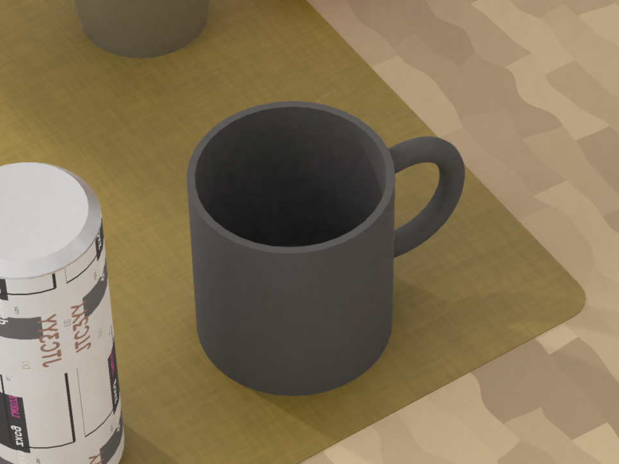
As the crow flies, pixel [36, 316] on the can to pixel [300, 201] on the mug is 0.173 m.
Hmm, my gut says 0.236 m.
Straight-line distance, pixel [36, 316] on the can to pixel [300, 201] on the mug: 0.173 m.
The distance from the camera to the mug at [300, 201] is 1.066 m.
